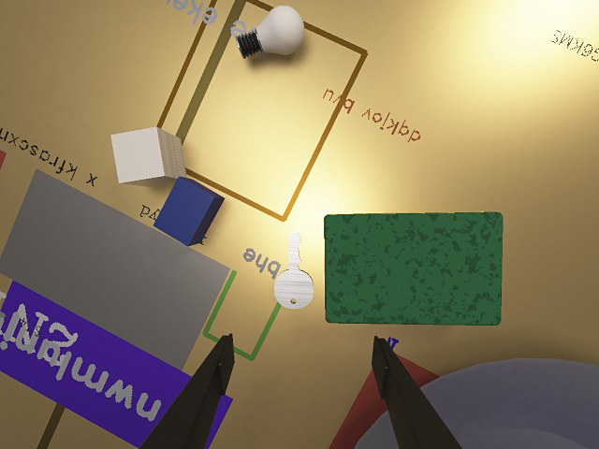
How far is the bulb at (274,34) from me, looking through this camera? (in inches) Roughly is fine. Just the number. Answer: 7
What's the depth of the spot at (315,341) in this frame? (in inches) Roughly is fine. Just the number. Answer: 8
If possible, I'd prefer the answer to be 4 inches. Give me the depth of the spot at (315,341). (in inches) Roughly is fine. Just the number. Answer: 8
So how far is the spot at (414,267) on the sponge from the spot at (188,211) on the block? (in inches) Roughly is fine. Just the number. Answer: 6
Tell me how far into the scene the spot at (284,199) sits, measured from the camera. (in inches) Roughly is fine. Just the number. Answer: 8
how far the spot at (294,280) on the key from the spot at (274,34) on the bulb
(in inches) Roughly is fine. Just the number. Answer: 6
